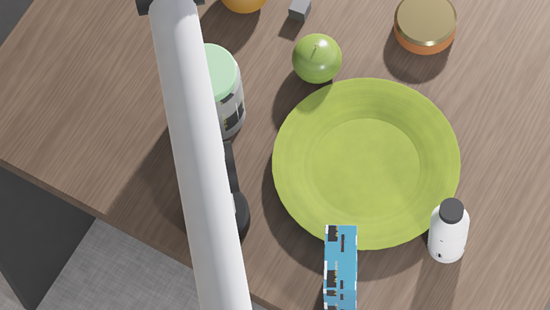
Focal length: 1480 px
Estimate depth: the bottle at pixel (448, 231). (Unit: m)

1.8 m

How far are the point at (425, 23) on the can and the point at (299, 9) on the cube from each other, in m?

0.17 m

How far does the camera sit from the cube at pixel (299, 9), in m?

2.03 m

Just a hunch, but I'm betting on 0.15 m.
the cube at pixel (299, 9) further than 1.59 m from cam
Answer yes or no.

Yes

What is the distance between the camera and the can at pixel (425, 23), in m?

1.99 m

